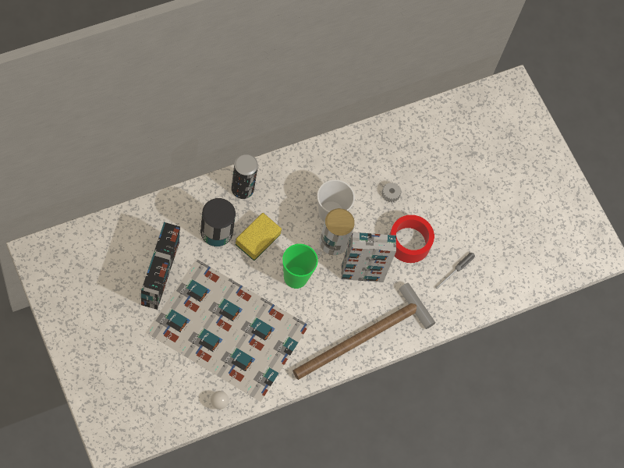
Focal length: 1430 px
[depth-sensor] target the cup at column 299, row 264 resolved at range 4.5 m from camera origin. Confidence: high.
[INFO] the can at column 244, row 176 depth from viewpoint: 4.44 m.
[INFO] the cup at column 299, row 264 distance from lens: 4.5 m.
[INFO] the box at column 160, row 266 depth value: 4.33 m.
